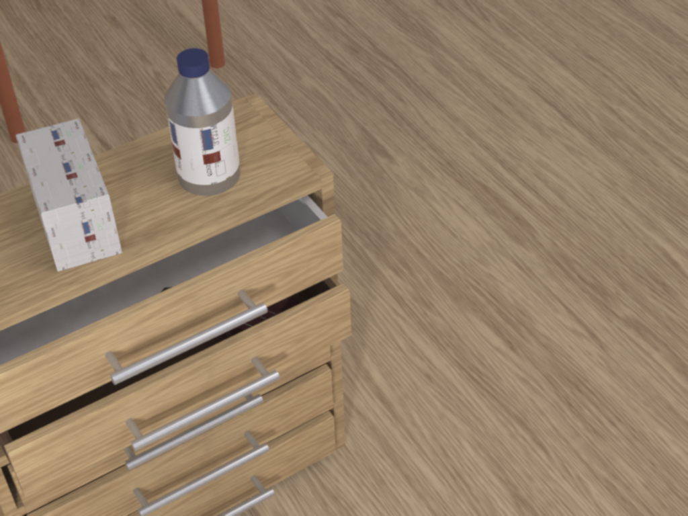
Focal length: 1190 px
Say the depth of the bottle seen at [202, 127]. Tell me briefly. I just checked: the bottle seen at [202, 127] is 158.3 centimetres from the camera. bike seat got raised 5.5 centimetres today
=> Along the camera's viewing axis, the bottle seen at [202, 127] is 158.3 centimetres out.
